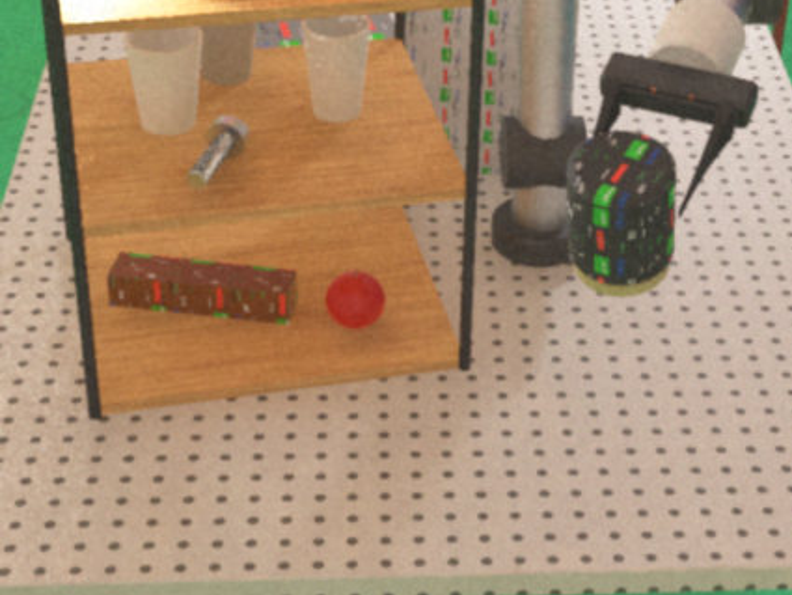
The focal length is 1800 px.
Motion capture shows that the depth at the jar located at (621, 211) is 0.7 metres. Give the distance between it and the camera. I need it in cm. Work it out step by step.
Distance from the camera = 70.0 cm, as given
So the depth is 70.0 cm.
